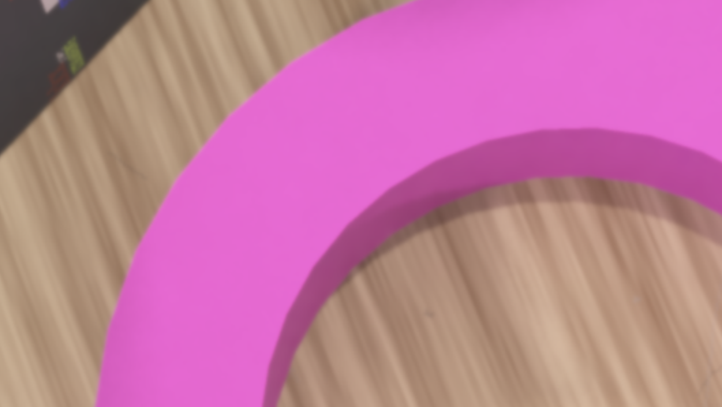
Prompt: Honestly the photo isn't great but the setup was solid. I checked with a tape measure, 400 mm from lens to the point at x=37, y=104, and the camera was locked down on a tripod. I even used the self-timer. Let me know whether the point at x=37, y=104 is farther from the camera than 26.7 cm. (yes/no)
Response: yes

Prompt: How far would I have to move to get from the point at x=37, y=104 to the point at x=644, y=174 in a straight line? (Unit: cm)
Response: 6.4

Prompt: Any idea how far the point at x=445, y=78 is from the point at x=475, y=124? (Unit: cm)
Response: 0.6

